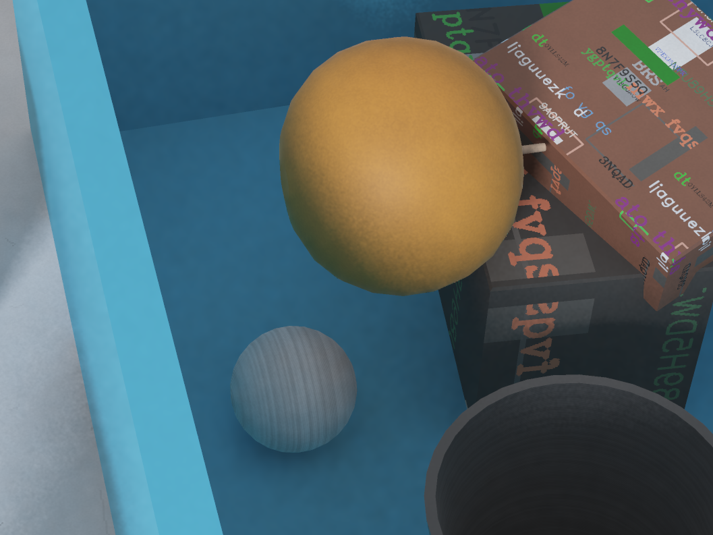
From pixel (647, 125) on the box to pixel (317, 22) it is 162 mm.
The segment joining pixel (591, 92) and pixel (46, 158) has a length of 174 mm.
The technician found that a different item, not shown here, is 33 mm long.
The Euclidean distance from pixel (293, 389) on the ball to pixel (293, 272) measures 88 mm.
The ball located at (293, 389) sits 549 mm from the camera.
